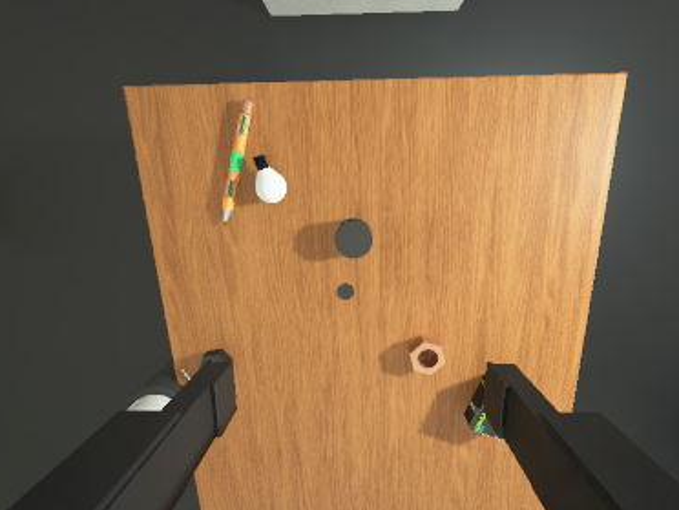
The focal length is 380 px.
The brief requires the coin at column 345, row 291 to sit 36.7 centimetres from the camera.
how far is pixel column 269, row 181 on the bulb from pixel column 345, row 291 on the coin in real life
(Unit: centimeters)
14.7 centimetres
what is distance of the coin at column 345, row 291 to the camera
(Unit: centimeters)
43.8 centimetres
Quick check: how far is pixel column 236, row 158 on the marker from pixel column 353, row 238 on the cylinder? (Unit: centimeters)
14.6 centimetres
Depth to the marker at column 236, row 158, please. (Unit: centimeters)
40.9 centimetres
